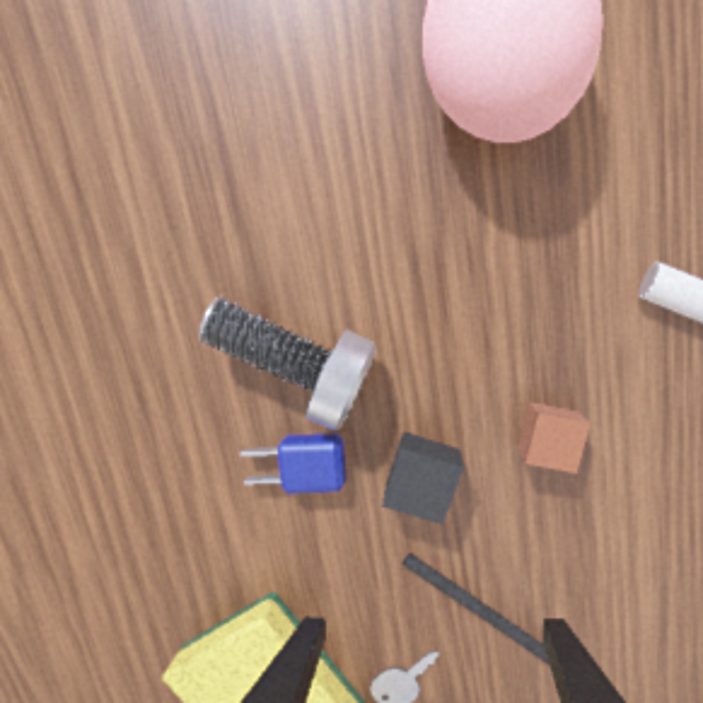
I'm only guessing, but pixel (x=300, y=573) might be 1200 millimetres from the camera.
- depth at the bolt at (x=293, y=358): 230 millimetres
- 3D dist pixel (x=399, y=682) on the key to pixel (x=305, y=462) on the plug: 126 millimetres
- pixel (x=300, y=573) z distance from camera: 269 millimetres
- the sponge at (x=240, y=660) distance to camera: 251 millimetres
